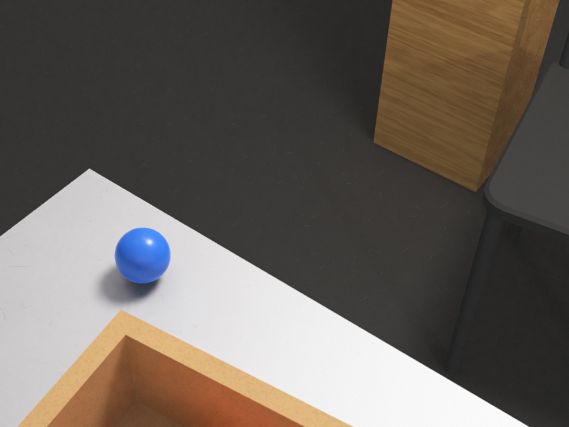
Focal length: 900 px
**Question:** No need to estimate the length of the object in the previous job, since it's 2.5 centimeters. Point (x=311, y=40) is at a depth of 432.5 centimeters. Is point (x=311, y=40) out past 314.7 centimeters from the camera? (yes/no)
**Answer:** yes

